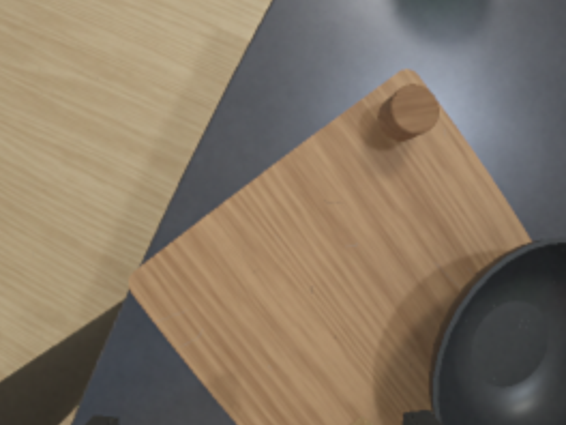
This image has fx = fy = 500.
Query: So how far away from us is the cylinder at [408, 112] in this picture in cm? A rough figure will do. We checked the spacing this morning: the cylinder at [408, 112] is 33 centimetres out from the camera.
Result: It's 33 centimetres.
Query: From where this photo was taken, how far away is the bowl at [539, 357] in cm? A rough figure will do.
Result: Depth: 38 centimetres.
